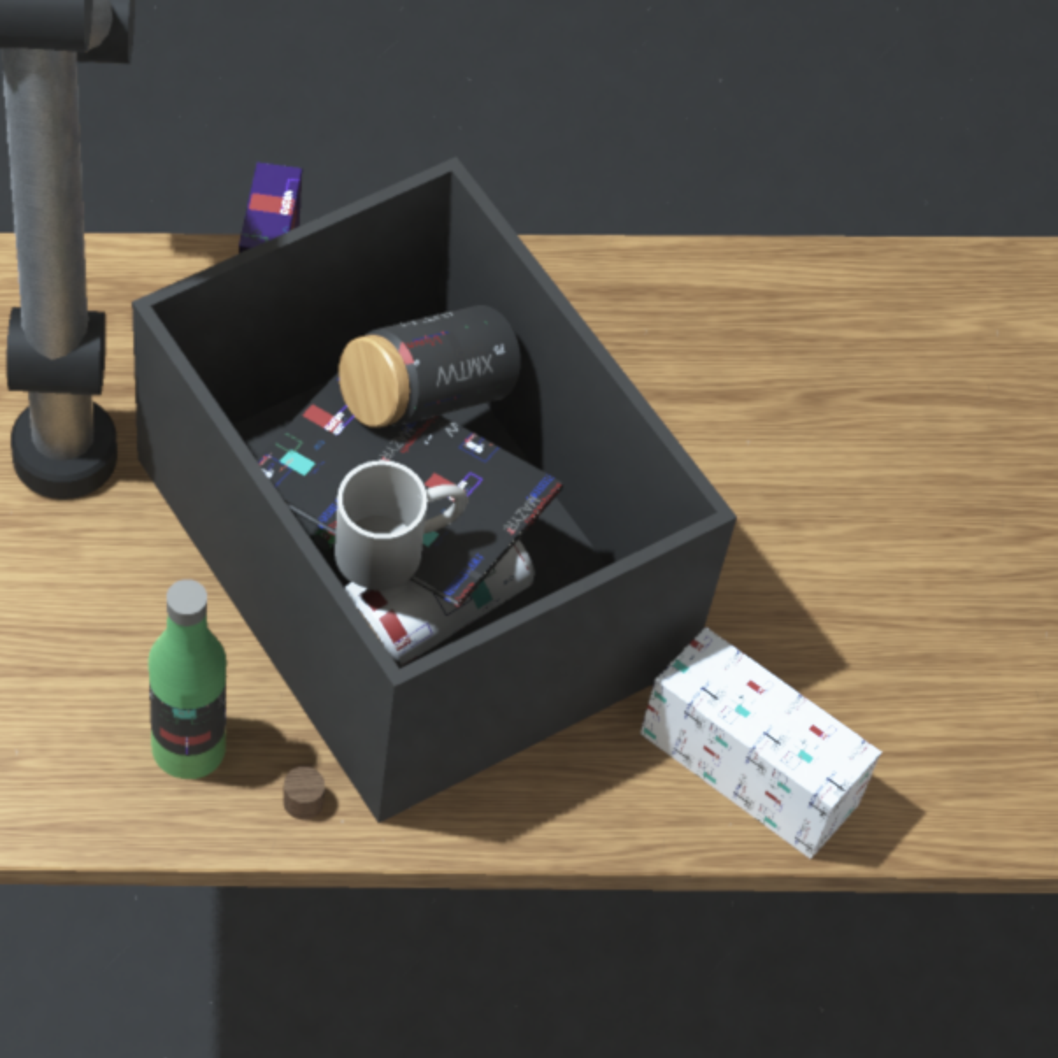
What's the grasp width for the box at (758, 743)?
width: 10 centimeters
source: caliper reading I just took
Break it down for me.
True size = 10.0 cm (from the question)
So the width is 10.0 cm.
